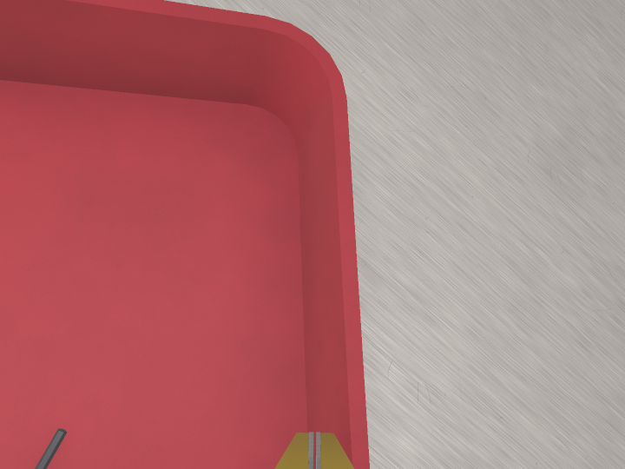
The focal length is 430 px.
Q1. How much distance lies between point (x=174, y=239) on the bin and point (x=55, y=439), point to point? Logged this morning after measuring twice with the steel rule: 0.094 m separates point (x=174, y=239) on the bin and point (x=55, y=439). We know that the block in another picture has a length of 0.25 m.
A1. 0.094 m.

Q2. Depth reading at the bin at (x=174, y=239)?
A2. 0.207 m.

